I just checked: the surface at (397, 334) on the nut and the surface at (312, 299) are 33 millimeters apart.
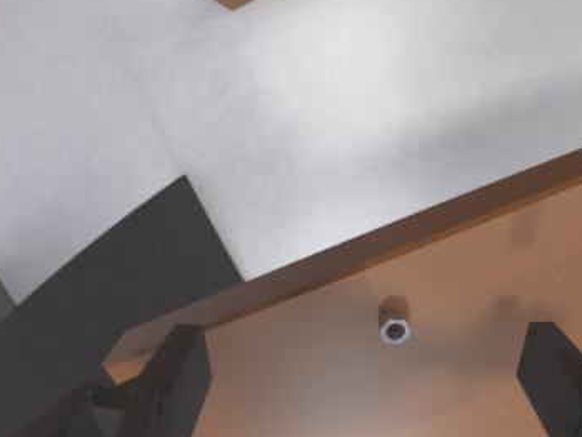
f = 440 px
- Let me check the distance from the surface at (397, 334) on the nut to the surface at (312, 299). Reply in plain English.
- Using the given value, 33 millimeters.
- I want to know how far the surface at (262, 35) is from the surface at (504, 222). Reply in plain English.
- It comes to 901 millimeters.
